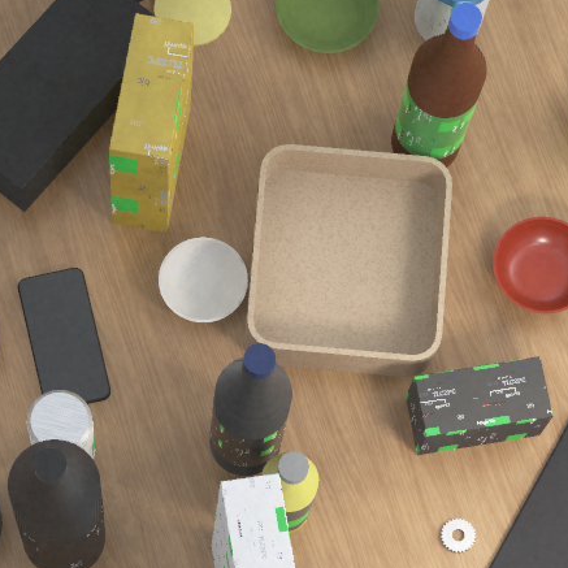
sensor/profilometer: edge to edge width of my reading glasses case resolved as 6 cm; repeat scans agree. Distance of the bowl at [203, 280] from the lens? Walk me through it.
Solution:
Actual size ≈ 9.5 cm
Opposite edges: (159, 280), (247, 280)
Size in the image = 247 − 159 = 88 px
Focal length ≈ 2090 px
Distance = focal length × actual size / size in the image = 2090 × 9.5 / 88 = 225.6 cm
